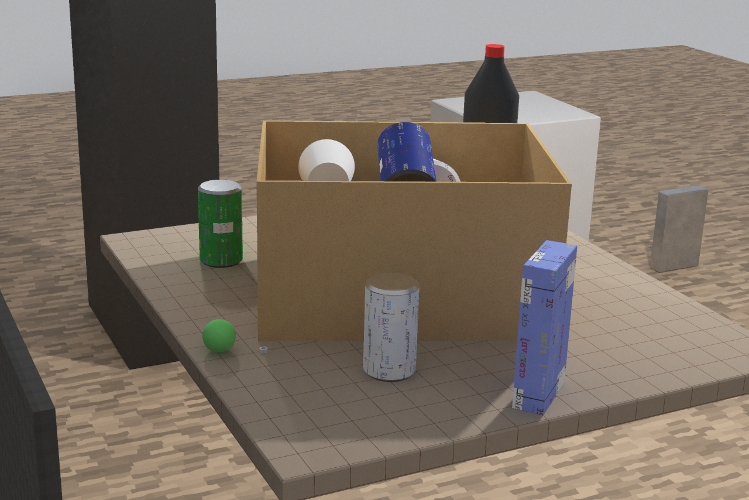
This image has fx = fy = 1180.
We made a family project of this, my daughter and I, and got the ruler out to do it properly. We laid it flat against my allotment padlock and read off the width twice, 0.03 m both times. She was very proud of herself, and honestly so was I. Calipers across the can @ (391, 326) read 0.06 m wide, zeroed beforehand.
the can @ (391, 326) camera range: 1.31 m
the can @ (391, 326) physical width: 0.06 m
